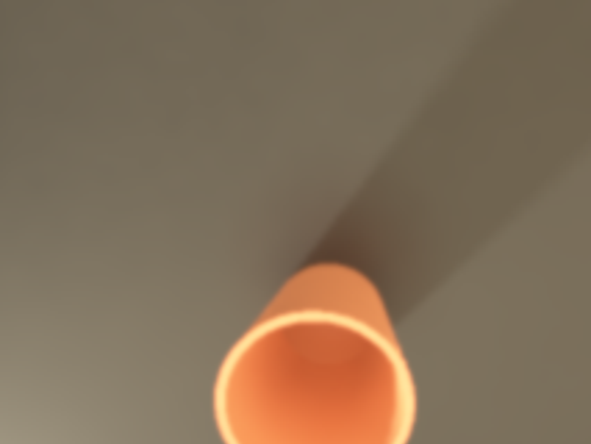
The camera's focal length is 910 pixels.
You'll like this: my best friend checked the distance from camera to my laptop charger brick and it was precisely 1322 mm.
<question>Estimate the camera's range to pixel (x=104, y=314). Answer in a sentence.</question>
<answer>The camera is separated from pixel (x=104, y=314) by 451 mm.</answer>
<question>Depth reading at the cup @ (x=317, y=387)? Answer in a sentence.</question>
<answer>The cup @ (x=317, y=387) is at a depth of 422 mm.</answer>
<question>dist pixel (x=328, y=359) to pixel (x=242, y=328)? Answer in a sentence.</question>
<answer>Measured in 3D, the distance from pixel (x=328, y=359) to pixel (x=242, y=328) is 44 mm.</answer>
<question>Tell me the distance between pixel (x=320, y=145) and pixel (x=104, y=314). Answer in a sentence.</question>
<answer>The distance from pixel (x=320, y=145) to pixel (x=104, y=314) is 134 mm.</answer>
